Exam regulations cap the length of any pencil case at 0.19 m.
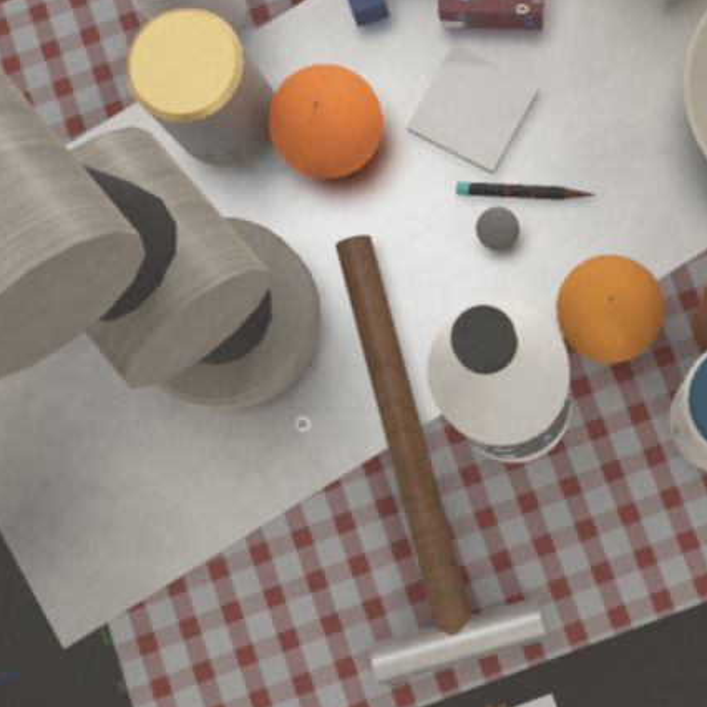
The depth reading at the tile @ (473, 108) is 0.96 m.
